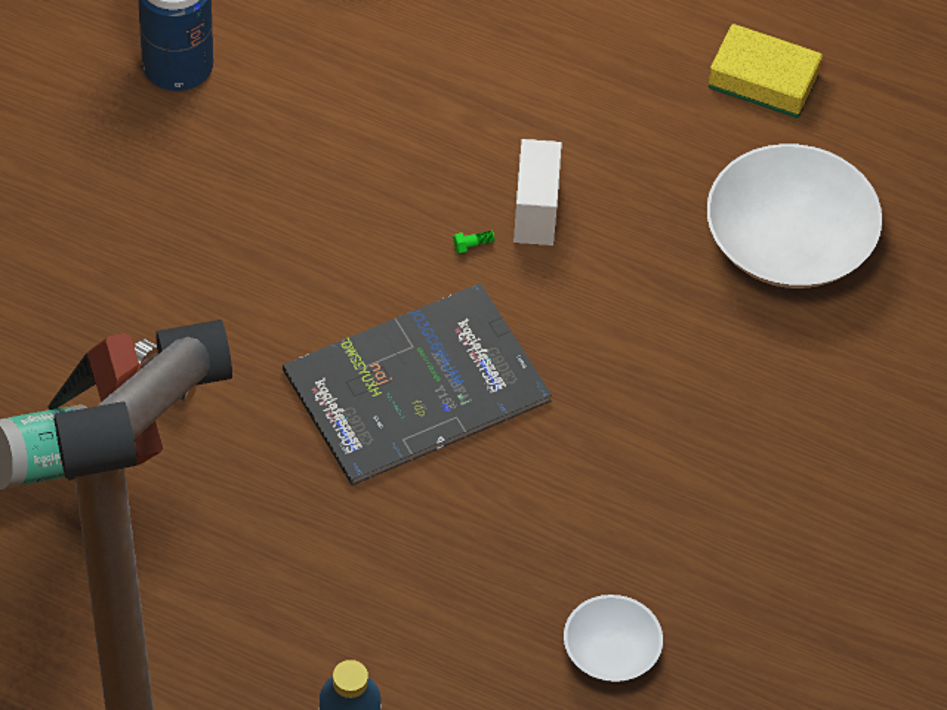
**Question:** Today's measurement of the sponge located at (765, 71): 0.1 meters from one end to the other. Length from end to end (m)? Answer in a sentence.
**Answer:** It's 0.1 meters long.

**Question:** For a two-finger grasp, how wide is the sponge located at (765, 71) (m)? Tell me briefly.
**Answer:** 0.07 meters wide.

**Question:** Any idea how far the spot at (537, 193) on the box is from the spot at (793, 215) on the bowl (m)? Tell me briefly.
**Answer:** Straight line: 0.26 meters.

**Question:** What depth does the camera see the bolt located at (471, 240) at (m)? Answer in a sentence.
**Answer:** That's 3.61 meters.

